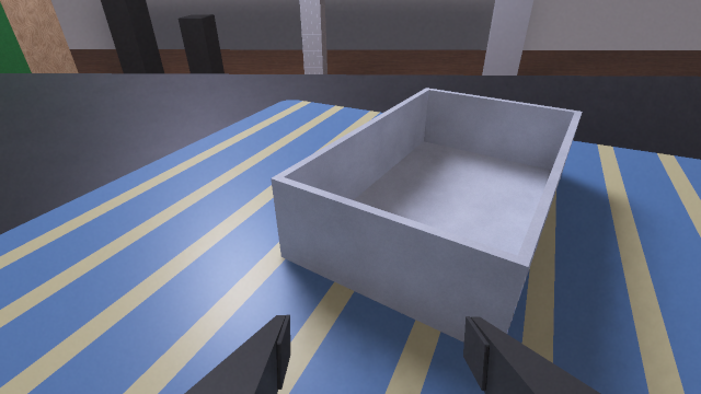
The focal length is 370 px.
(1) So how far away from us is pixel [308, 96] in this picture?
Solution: roughly 47.9 cm
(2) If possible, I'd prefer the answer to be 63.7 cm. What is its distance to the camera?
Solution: roughly 47.9 cm
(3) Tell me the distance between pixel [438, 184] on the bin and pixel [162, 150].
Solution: roughly 24.6 cm
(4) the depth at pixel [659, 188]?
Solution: roughly 27.5 cm
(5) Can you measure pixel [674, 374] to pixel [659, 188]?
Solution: roughly 17.7 cm
